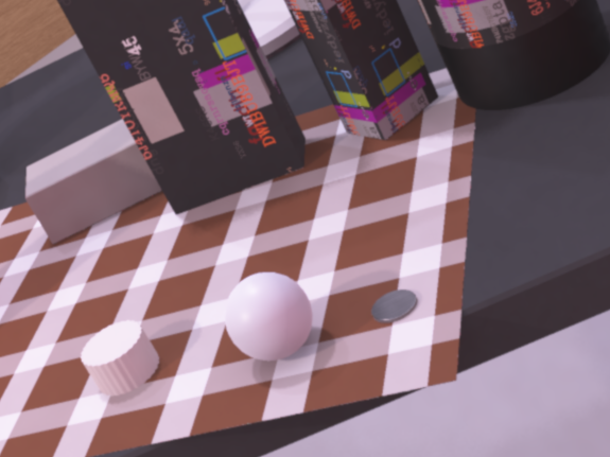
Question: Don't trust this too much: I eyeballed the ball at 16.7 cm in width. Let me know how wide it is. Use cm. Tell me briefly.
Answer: Around 3.9 cm, I'd say.

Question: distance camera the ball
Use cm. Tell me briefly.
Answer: Maybe 54.3 cm.

